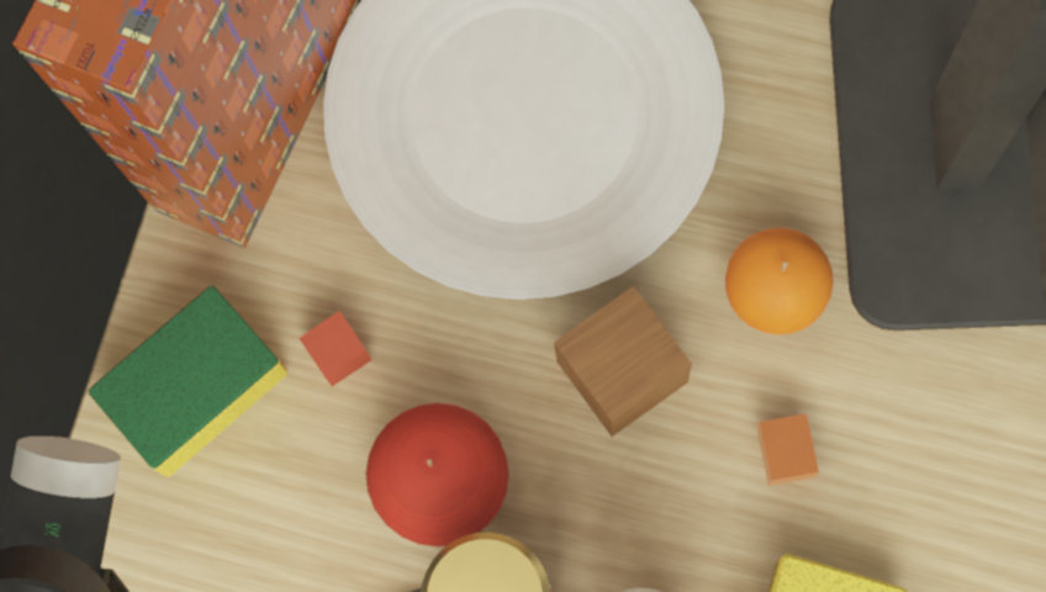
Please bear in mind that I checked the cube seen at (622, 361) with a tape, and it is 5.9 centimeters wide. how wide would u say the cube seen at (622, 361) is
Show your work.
Actual span: about 5.9 cm, as given
There's nothing to calculate: the width is 5.9 cm.
